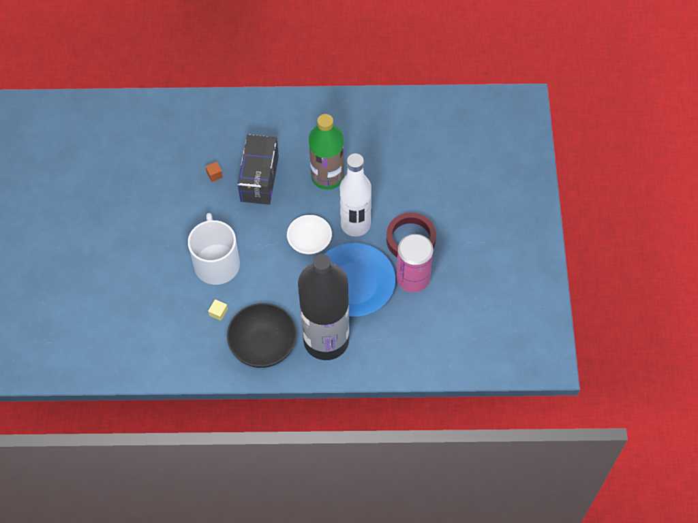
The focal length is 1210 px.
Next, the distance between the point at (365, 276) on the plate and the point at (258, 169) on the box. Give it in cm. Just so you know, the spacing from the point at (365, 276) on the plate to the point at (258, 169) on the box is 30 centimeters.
30cm
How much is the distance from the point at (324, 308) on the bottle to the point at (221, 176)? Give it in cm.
51cm
